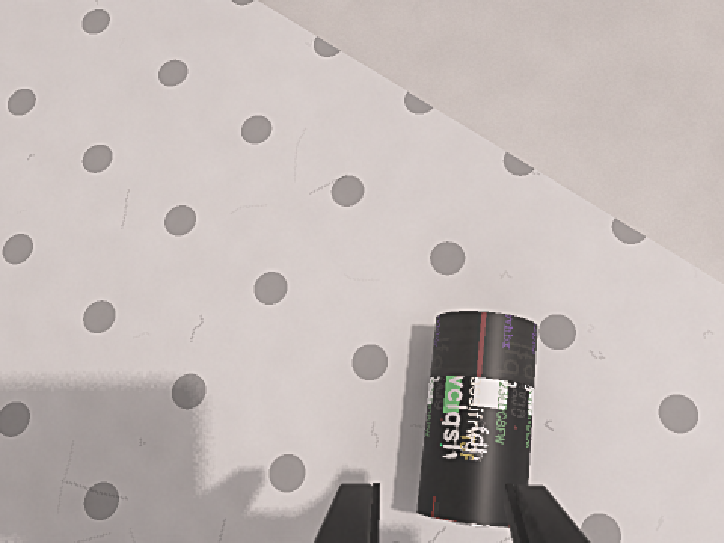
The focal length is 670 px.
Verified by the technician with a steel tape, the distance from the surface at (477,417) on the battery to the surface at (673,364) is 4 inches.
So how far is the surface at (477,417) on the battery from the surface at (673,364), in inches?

4 inches

